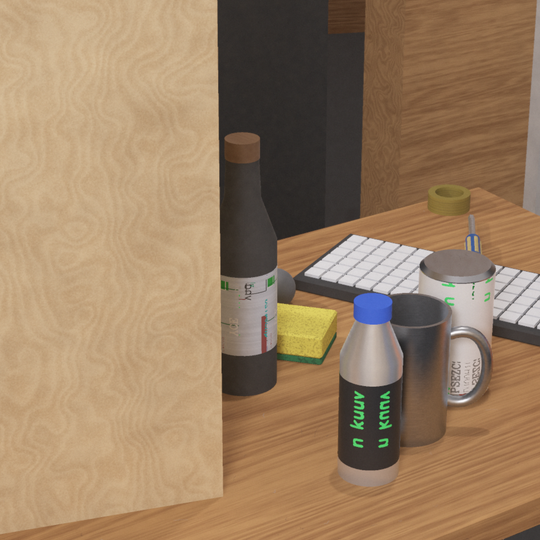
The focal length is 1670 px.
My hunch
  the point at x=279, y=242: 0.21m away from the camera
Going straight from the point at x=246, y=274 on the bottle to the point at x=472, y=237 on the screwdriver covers 0.41m.
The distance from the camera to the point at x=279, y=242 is 1.79m.
